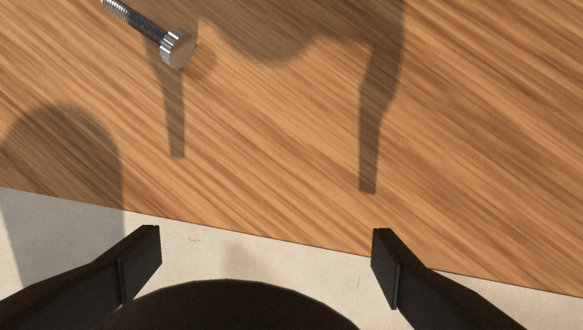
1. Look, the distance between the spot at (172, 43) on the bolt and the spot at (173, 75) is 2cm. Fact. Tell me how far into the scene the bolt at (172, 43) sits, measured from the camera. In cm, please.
12.1 cm
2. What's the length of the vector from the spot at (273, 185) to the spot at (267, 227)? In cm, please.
1.9 cm
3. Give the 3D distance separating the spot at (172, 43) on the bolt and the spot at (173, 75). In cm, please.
2 cm
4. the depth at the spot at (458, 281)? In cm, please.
12.2 cm
